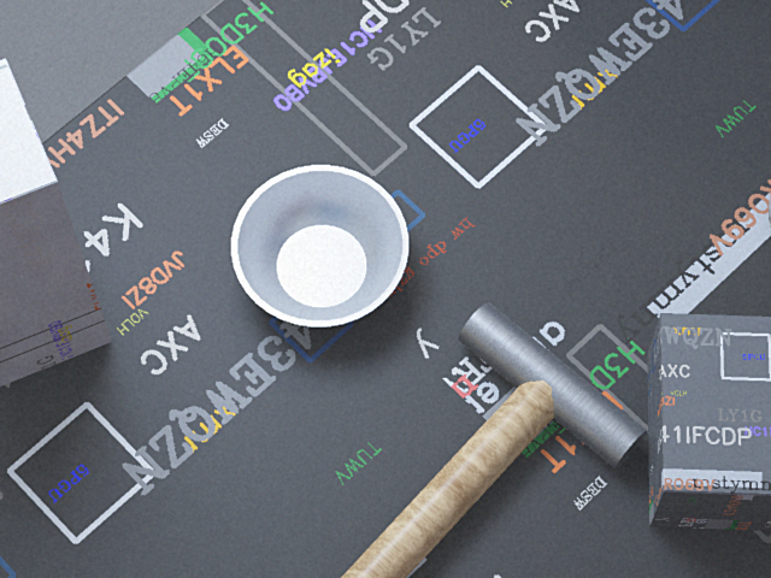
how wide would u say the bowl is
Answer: That'd be about 95 mm.
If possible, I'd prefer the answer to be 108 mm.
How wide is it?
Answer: Somewhere near 95 mm.
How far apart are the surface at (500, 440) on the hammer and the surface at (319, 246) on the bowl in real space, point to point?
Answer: Around 157 mm.
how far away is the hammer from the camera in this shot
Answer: The hammer sits about 1068 mm away.
